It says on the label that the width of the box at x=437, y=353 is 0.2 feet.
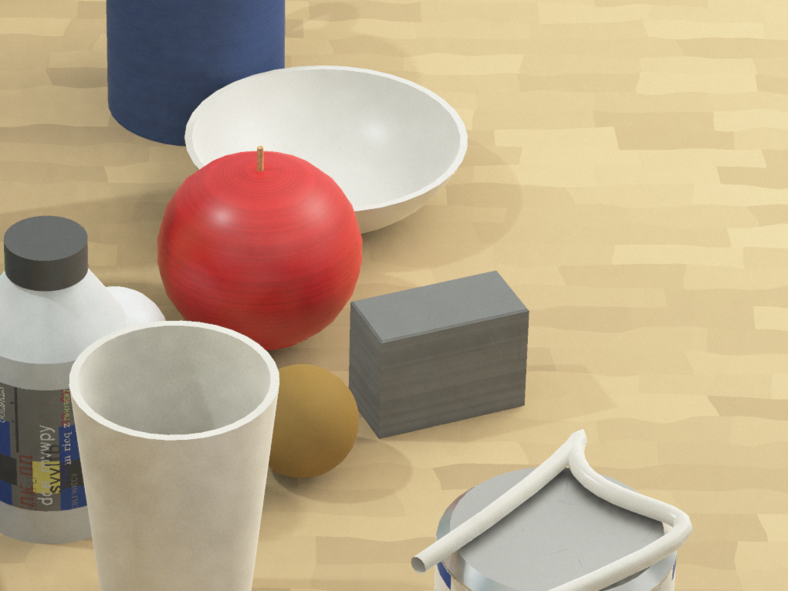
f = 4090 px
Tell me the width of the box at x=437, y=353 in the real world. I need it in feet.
0.2 feet
